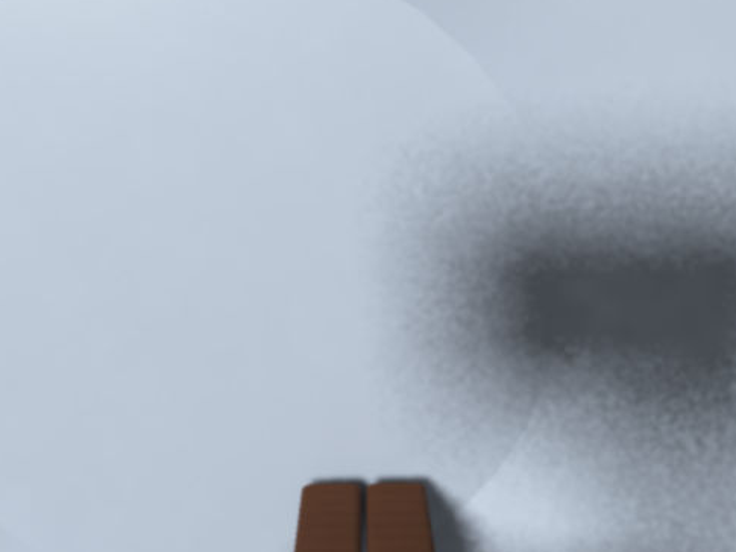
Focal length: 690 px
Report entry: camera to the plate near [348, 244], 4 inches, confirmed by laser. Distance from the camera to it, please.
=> 4 inches
